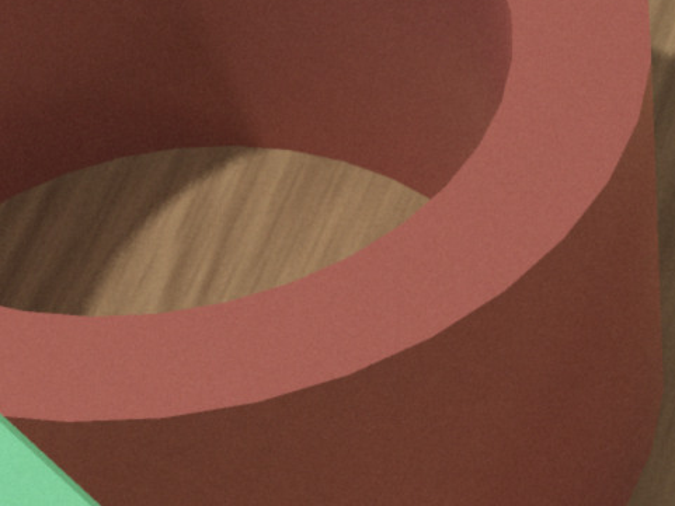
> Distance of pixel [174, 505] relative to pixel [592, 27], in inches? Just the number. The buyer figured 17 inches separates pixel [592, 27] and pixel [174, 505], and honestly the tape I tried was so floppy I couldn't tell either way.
2.7
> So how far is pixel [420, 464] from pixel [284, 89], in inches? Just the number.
3.4
